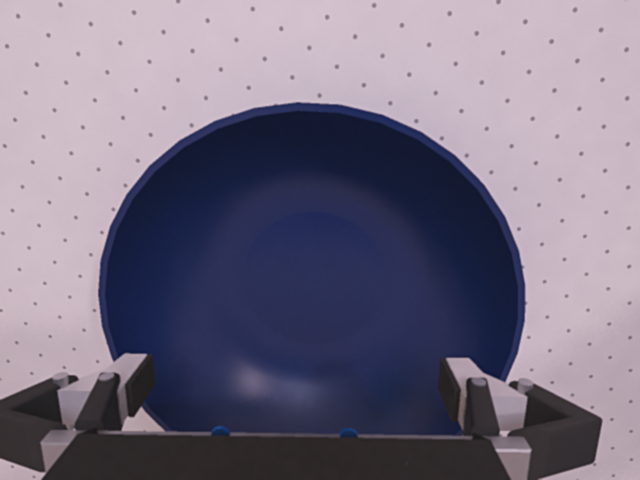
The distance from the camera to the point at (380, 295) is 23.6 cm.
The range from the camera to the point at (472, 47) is 20.1 cm.
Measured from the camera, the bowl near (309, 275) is 23.4 cm away.
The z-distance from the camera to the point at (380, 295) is 23.6 cm.
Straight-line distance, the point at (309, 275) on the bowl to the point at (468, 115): 10.9 cm.
